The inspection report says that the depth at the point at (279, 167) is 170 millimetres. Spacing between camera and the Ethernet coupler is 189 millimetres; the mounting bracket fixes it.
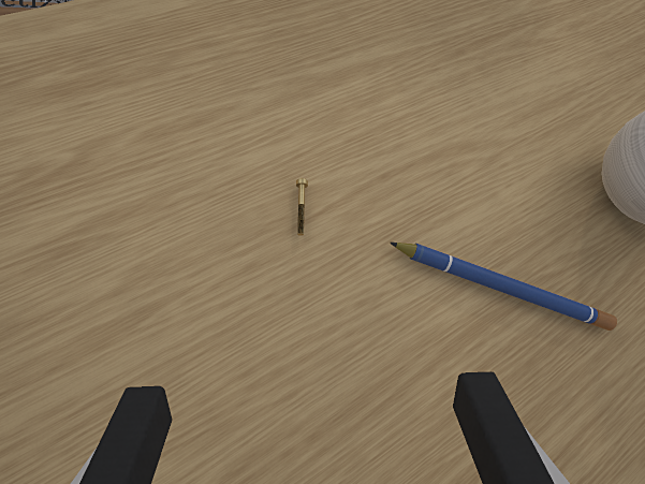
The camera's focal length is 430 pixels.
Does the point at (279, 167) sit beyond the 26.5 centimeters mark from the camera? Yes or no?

no

